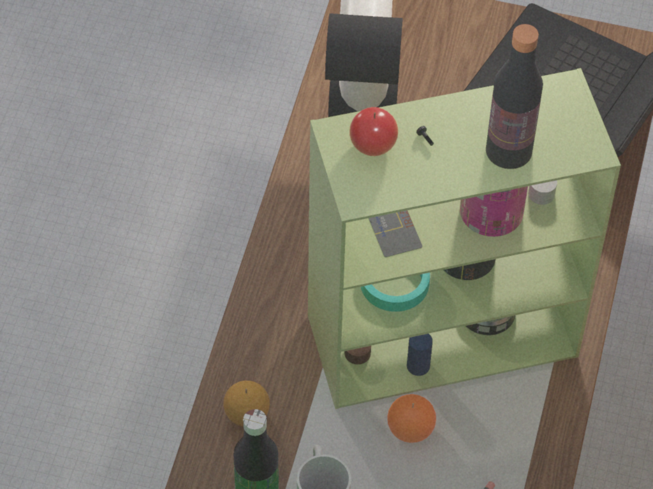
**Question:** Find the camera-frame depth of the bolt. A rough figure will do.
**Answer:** Approx. 269 cm

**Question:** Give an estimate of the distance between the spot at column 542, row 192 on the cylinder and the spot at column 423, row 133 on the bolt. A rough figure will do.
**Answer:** Approx. 22 cm

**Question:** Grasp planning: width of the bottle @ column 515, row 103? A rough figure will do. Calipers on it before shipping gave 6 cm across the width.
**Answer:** 6 cm

